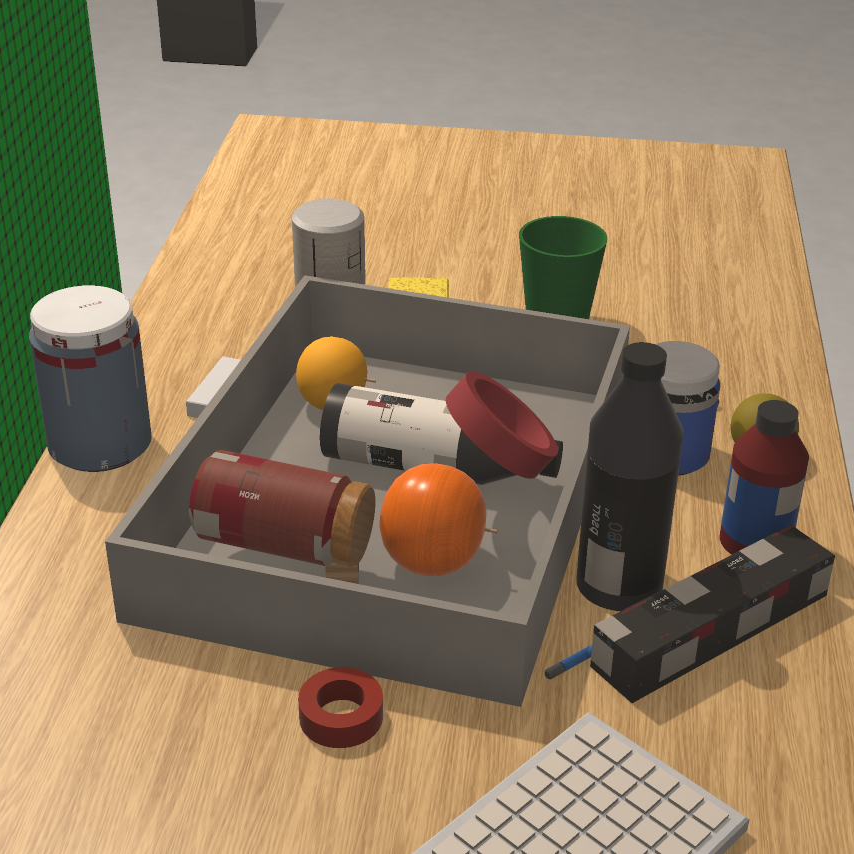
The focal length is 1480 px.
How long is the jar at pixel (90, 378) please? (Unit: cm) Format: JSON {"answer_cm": 15}
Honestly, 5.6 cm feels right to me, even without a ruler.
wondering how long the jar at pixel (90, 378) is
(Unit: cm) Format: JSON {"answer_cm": 15}
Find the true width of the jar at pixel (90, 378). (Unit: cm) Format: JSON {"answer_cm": 8.3}
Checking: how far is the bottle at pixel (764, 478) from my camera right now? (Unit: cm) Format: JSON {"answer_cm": 109.7}
